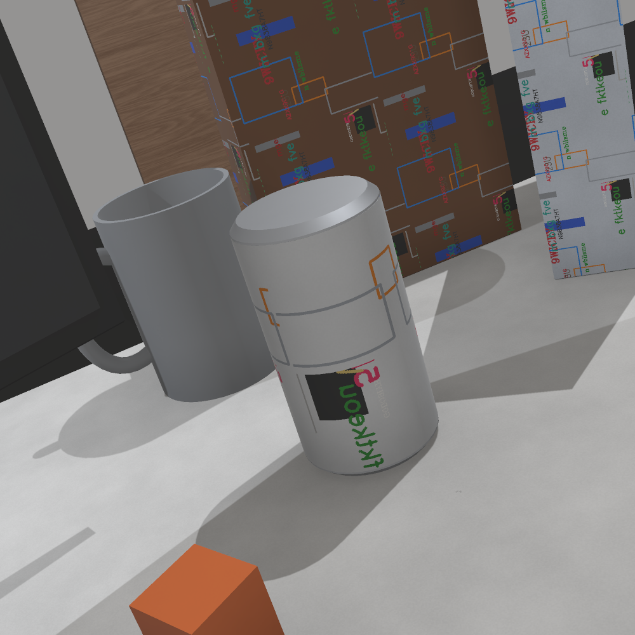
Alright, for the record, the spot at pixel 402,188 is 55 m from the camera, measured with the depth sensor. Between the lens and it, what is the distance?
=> That 55 m doesn't fit this picture. I'd estimate 55 centimetres.
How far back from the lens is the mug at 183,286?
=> It's roughly 46.2 centimetres from the lens.
